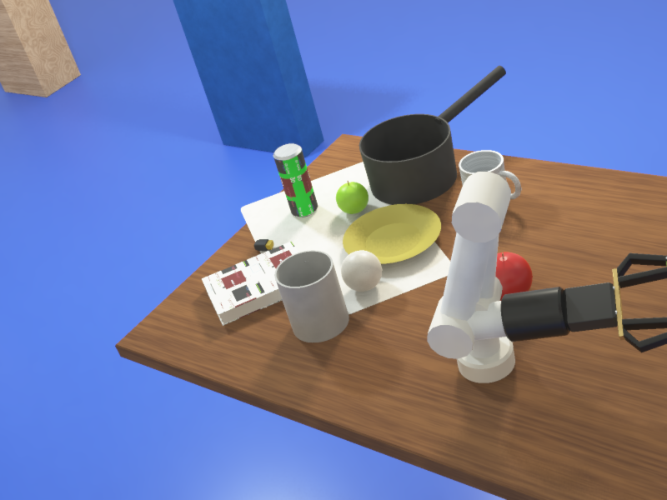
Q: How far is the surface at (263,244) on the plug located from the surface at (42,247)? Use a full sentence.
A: The segment joining the surface at (263,244) on the plug and the surface at (42,247) has a length of 175.2 cm.
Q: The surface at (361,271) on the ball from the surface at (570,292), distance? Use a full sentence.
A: Going straight from the surface at (361,271) on the ball to the surface at (570,292) covers 38.6 cm.
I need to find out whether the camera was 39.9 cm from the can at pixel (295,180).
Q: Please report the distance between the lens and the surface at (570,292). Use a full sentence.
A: The depth of the surface at (570,292) is 114.5 cm.
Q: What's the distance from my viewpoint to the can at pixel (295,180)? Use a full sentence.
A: The depth of the can at pixel (295,180) is 164.7 cm.
